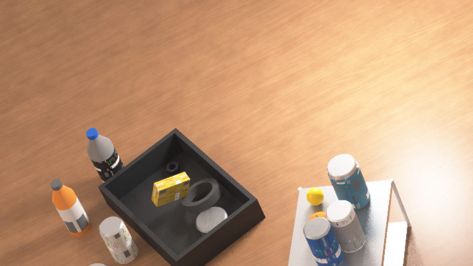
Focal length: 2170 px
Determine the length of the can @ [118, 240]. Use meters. 0.13
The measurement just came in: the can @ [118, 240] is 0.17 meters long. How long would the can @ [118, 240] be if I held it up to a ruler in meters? 0.17
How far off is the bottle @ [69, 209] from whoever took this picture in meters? 7.19
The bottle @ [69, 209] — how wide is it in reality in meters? 0.07
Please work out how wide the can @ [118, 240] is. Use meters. 0.08
